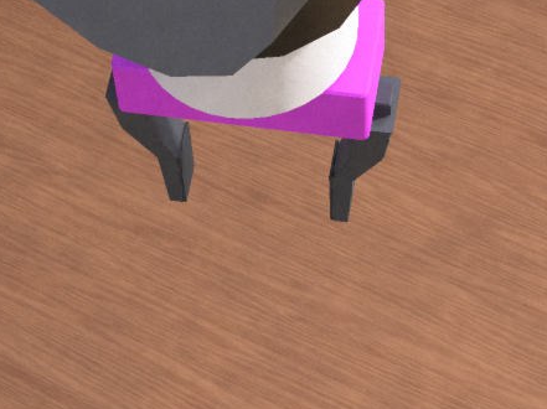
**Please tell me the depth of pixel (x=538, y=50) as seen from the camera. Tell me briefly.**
Close to 236.8 cm.

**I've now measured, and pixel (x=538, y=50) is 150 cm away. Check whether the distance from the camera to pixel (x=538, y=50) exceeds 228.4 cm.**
No.

